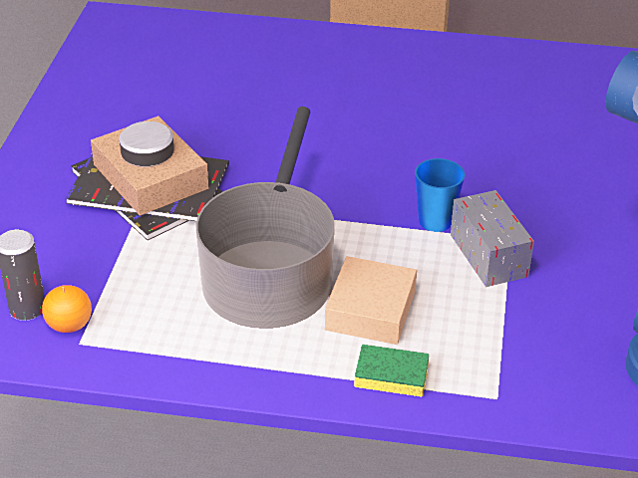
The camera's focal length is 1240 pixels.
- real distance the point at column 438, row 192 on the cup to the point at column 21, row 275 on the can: 0.63 m
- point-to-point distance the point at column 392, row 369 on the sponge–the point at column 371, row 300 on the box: 0.12 m
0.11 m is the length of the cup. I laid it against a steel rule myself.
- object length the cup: 0.11 m
